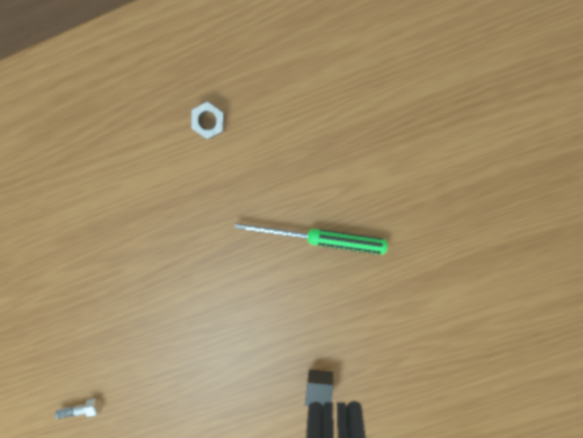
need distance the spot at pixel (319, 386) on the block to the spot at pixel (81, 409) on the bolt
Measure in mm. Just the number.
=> 246
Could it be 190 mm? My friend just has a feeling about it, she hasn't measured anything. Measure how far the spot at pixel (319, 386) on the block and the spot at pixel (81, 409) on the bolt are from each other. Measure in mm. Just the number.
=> 246
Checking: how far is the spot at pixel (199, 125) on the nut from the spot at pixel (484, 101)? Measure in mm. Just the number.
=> 242
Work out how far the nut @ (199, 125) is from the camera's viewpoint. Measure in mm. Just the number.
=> 371
